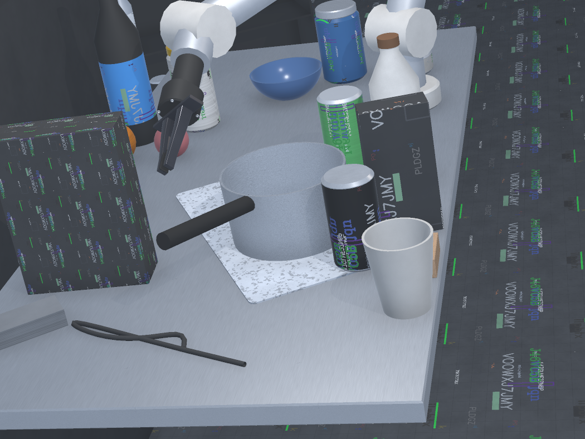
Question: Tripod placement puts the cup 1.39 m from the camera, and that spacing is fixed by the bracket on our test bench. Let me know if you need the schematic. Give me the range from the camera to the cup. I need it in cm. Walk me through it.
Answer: Depth ≈ 139.0 cm (your figure)
There's nothing to calculate: the depth is 139.0 cm.
